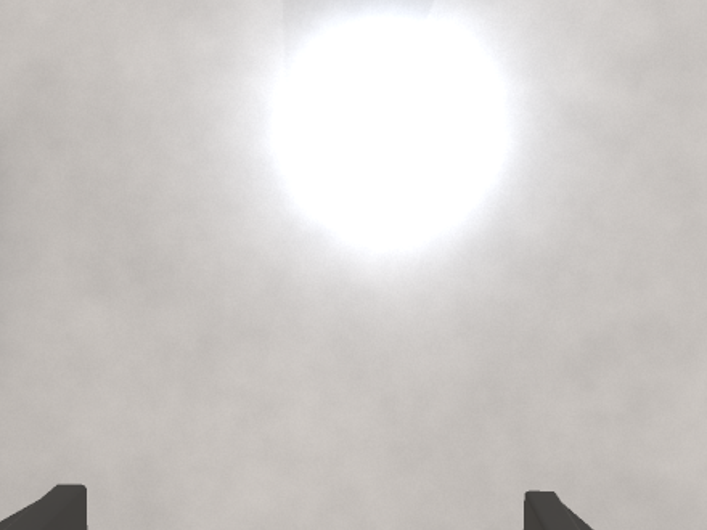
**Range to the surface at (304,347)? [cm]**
30

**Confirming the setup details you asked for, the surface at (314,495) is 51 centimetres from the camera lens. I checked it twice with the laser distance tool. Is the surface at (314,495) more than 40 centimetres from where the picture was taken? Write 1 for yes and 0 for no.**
1

